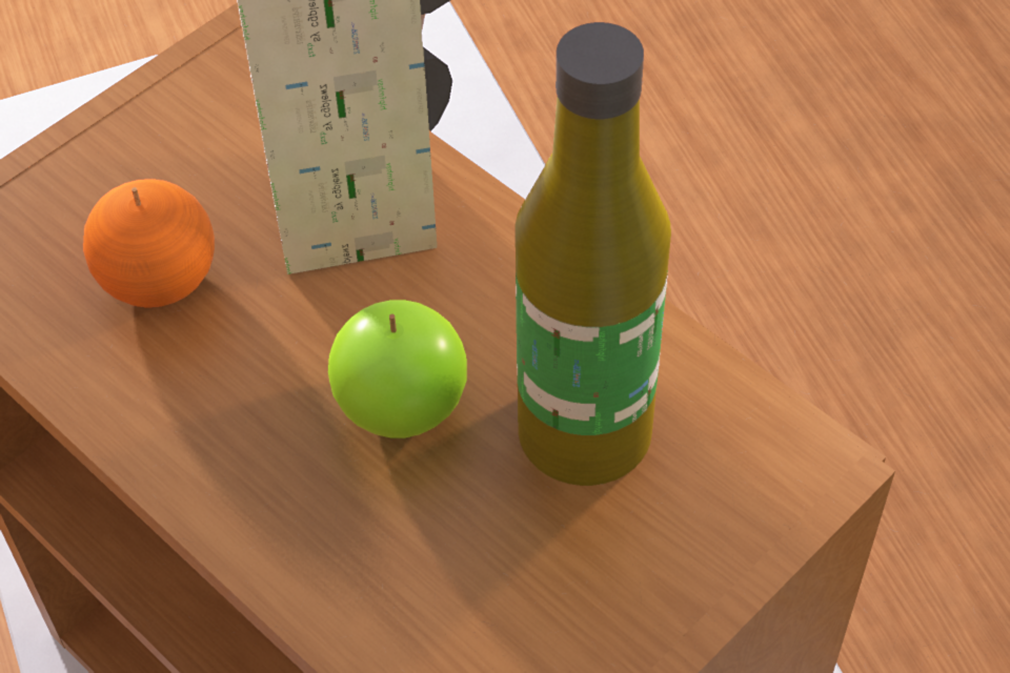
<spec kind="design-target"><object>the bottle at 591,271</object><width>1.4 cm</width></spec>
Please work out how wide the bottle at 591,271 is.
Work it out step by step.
Depth ~ 66.2 cm
Edges: (516, 253), (668, 253)
Span in the image = 668 - 516 = 152 px
Focal length ~ 1750 px
Actual span = depth * span in the image / focal length = 66.2 * 152 / 1750 = 5.7 cm
